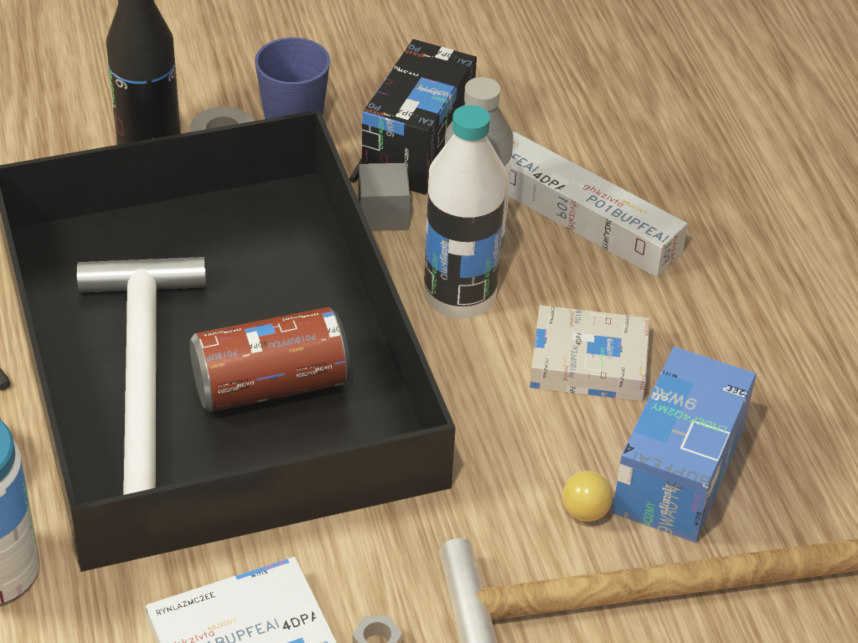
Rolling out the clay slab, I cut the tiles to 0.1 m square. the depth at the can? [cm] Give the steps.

Actual size ≈ 12.8 cm
Opposite edges: (193, 374), (347, 343)
Apparent size = √((347 - 193)² + (374 - 343)²) = 157 px
Focal length ≈ 1900 px
Distance = focal length × actual size / apparent size = 1900 × 12.8 / 157 = 154.9 cm
